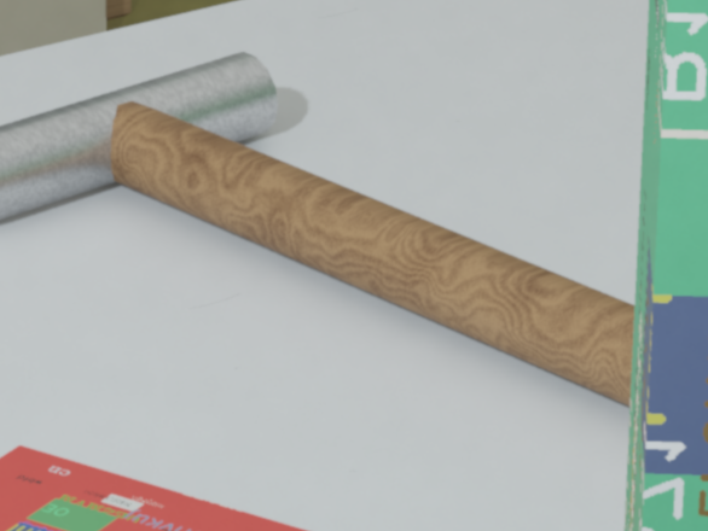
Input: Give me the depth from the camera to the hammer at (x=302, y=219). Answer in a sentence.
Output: I'd say 923mm.
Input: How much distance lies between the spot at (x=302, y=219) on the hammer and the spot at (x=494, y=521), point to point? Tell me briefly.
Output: Straight line: 153mm.
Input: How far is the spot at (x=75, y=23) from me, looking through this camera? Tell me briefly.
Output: Somewhere near 2834mm.
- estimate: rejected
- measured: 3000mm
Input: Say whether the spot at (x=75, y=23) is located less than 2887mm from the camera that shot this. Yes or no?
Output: no
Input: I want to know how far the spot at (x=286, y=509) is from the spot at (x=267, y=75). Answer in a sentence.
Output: I get 261mm.
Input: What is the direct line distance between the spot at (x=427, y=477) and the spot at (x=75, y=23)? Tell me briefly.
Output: 2167mm
